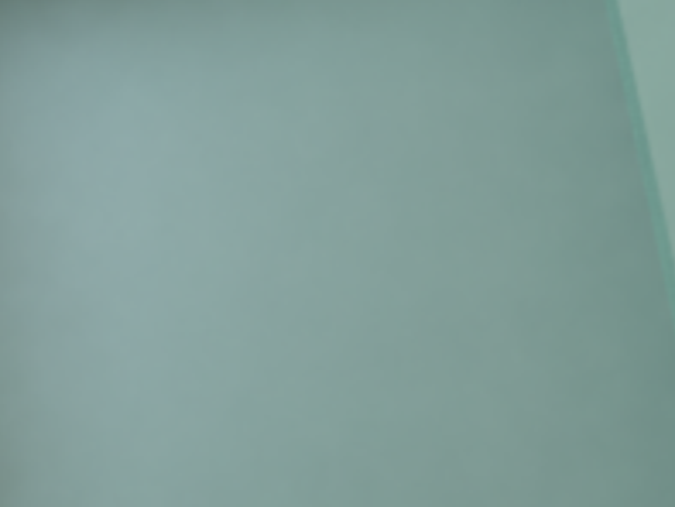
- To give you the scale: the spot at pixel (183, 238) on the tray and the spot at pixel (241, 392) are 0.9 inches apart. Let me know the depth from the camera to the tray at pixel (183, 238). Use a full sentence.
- The camera sees the tray at pixel (183, 238) at a depth of 8 inches.
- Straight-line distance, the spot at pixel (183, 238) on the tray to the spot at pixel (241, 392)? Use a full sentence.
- A straight line from the spot at pixel (183, 238) on the tray to the spot at pixel (241, 392) would be 0.9 inches long.
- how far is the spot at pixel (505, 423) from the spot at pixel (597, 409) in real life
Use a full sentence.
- The Euclidean distance from the spot at pixel (597, 409) to the spot at pixel (505, 423) measures 0.4 inches.
